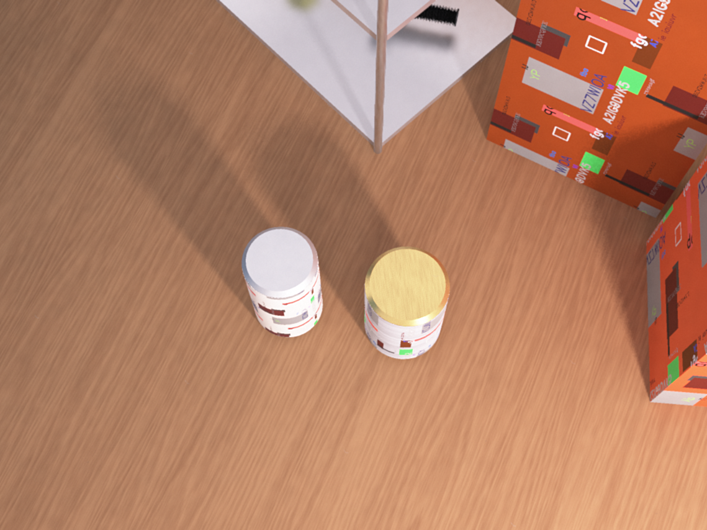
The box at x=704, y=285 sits 79 cm from the camera.
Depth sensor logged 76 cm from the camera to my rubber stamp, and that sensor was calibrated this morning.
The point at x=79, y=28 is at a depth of 108 cm.
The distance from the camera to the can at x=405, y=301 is 84 cm.
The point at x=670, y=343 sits 87 cm from the camera.
